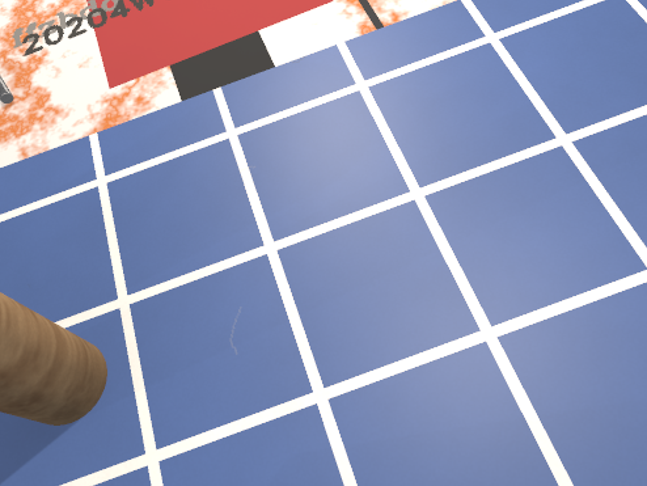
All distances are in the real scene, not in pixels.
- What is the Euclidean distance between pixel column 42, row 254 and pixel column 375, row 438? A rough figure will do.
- 5 inches
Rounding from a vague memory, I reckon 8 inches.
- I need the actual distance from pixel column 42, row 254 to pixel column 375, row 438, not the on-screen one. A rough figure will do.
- 5 inches
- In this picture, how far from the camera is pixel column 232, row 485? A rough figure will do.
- 6 inches
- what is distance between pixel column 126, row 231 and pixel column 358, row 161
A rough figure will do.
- 3 inches
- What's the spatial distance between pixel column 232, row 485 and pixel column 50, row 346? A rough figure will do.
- 2 inches
